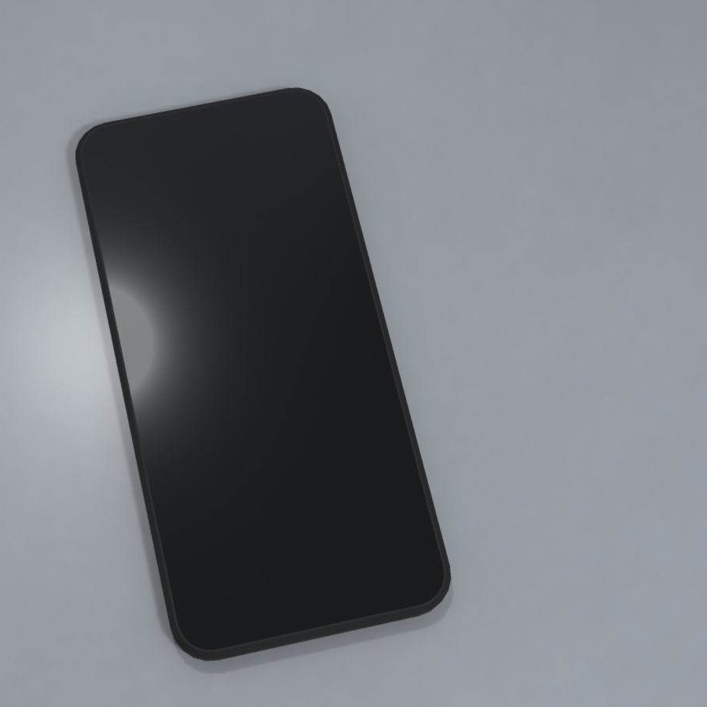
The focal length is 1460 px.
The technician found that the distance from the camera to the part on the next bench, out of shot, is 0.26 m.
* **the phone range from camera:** 0.374 m
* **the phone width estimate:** 0.07 m
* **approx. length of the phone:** 0.145 m
